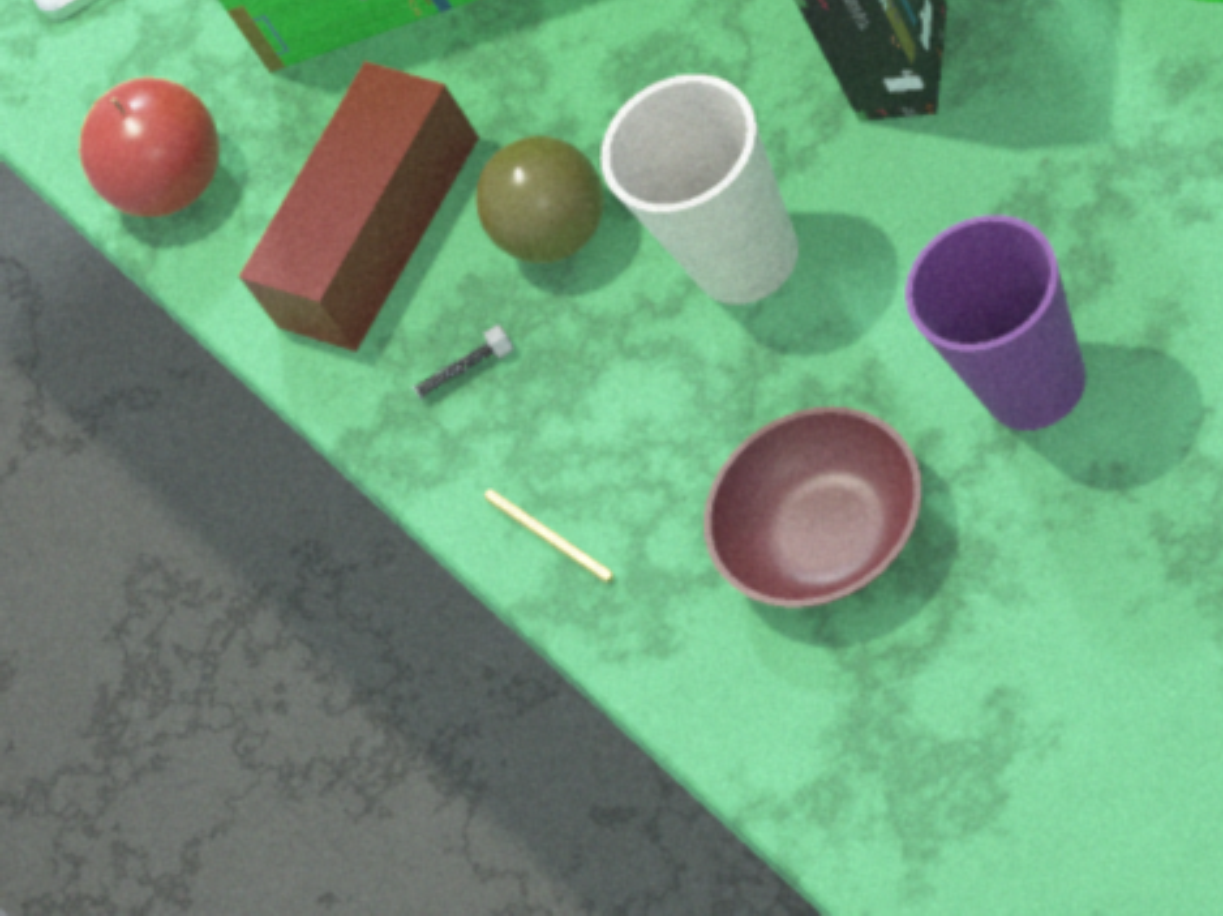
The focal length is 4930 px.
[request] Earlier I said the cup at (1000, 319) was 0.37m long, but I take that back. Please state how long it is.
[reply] Around 0.09m
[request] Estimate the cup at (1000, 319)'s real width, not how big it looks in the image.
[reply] Around 0.06m
